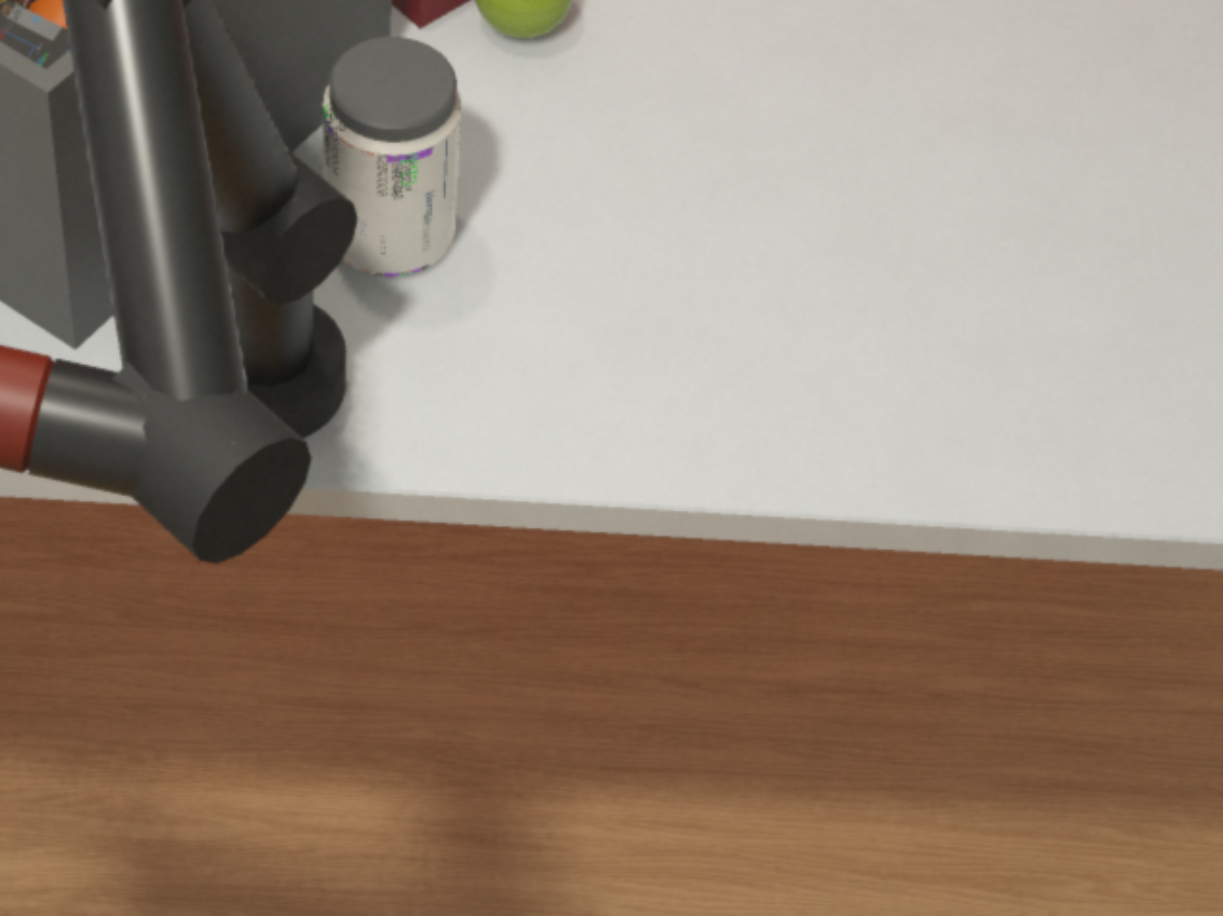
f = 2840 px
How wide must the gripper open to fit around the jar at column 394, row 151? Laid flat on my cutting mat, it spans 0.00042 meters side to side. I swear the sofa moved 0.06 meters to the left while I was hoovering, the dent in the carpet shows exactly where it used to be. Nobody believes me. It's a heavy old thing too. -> It looks closer to 0.08 meters, so I'd double-check that 0.00042 meters.
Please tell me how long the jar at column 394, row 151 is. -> 0.15 meters
